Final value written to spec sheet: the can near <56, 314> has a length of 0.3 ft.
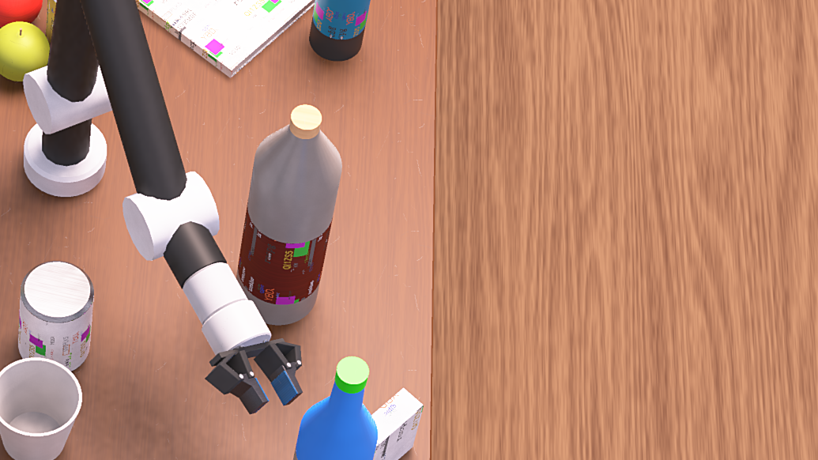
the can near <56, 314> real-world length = 0.3 ft
